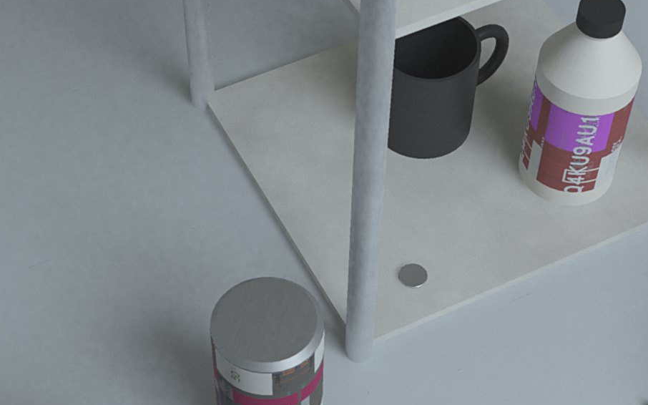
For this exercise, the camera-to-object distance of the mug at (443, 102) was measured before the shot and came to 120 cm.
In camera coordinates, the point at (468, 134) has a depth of 127 cm.
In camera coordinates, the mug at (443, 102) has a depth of 120 cm.
